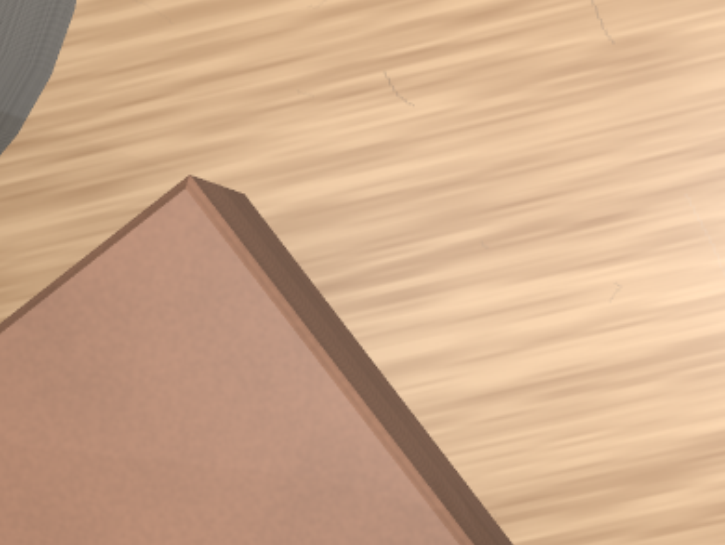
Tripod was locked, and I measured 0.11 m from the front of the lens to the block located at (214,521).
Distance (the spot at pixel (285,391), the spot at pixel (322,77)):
0.06 m
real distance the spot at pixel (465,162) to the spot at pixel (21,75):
0.07 m
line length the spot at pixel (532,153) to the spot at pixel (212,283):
0.06 m
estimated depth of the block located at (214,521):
0.11 m
